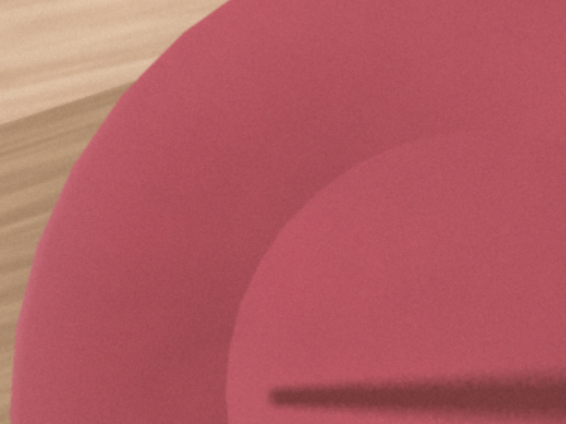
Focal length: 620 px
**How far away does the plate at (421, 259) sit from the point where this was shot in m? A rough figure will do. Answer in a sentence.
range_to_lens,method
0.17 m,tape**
That's given as 0.17 m.

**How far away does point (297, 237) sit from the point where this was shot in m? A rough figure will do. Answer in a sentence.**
It's 0.17 m away.

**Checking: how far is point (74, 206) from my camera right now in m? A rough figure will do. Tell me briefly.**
Depth: 0.16 m.

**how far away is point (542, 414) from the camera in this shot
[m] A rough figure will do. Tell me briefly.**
Depth: 0.17 m.

